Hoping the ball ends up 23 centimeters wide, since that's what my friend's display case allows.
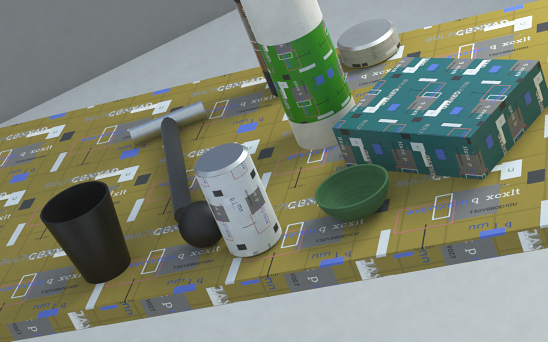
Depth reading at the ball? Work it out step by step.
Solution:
Real size ≈ 4.6 cm
Edge pixels: (180, 233), (214, 218)
Size in pixels = √((214 − 180)² + (233 − 218)²) = 37 px
Focal length ≈ 1360 px
Depth = focal length × real size ÷ size in pixels = 1360 × 4.6 ÷ 37 = 169.1 cm
